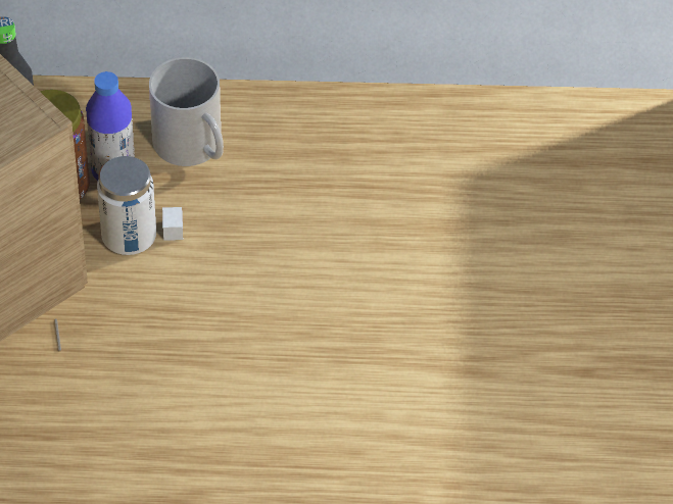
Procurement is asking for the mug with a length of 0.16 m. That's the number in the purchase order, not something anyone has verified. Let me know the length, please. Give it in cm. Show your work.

Depth ≈ 338.1 cm
Opposite edges: (182, 57), (189, 165)
Size in the image = sqrt((189 - 182)^2 + (165 - 57)^2) = 108 px
Focal length ≈ 2590 px
True size = depth * size in the image / focal length = 338.1 * 108 / 2590 = 14.1 cm
